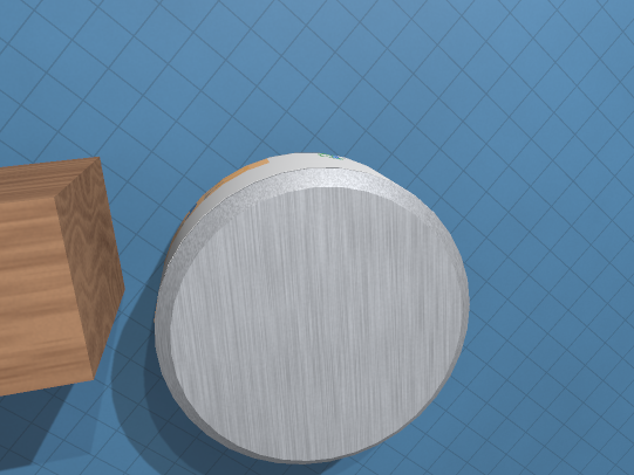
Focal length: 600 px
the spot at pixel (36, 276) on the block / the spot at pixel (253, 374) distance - 2.3 in
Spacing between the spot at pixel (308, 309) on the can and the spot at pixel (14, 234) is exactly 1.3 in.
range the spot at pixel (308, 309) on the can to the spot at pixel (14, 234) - 1.3 in
